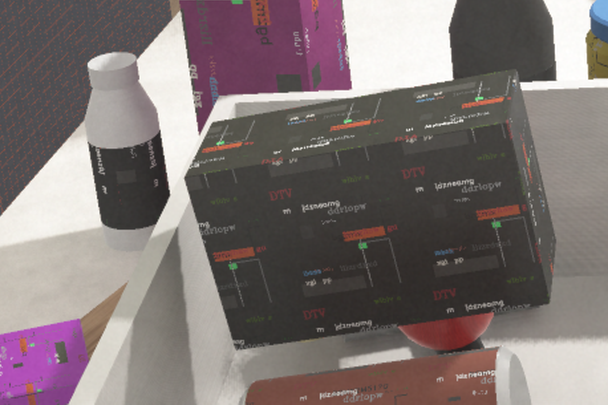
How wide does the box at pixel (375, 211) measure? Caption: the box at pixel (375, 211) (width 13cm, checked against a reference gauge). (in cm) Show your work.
True span ~ 13.0 cm, as given
No estimate is needed, so the answer is 13.0 cm.
